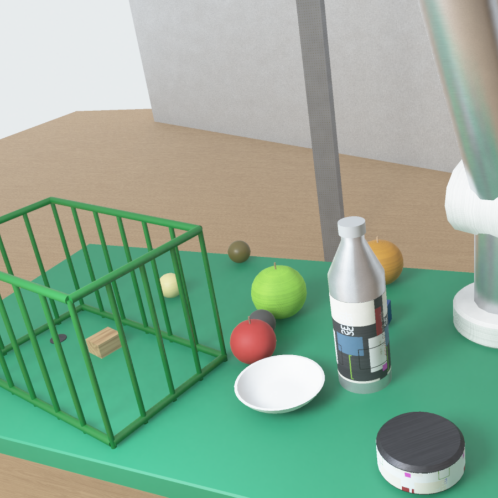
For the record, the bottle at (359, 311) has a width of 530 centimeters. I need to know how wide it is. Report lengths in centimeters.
Roughly 6.2 centimeters. The 530 centimeters figure must have the wrong number or unit.

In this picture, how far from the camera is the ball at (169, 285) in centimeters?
100.4 centimeters

